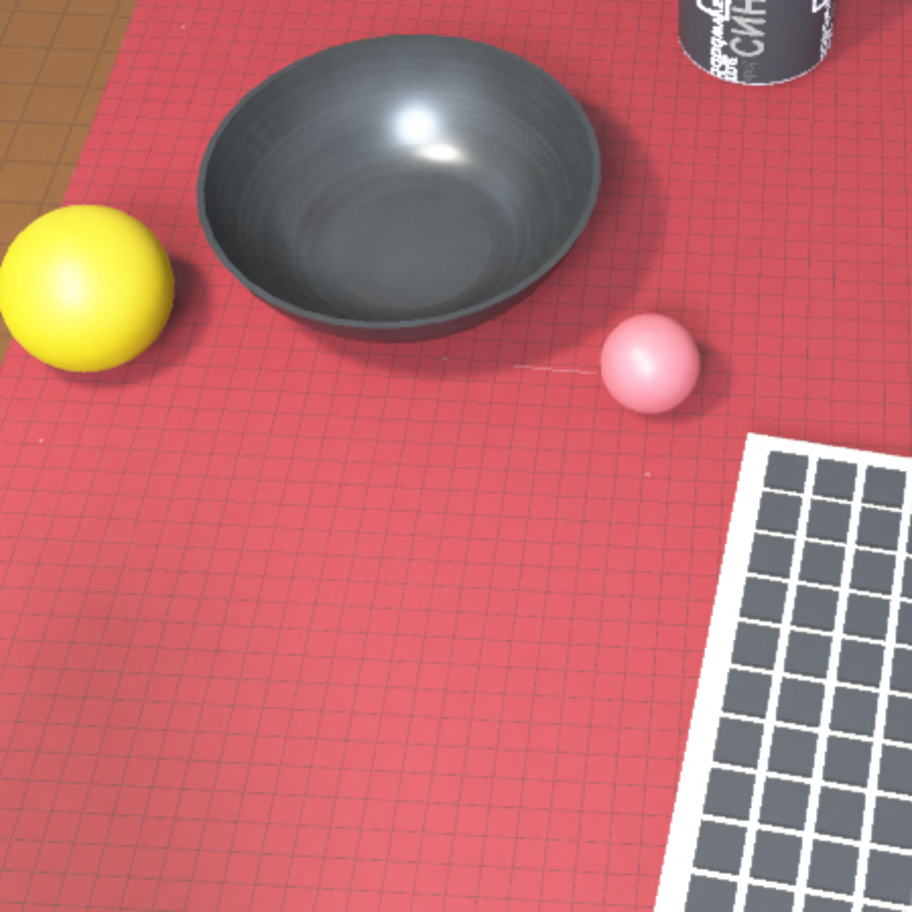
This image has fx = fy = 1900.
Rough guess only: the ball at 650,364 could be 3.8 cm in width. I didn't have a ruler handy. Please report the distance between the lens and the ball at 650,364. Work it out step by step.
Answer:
Real size ~ 3.8 cm
Endpoints: (615, 398), (684, 329)
Apparent size = sqrt((684 - 615)**2 + (398 - 329)**2) = 98 px
Depth = focal length * real size / apparent size = 1900 * 3.8 / 98 = 73.7 cm
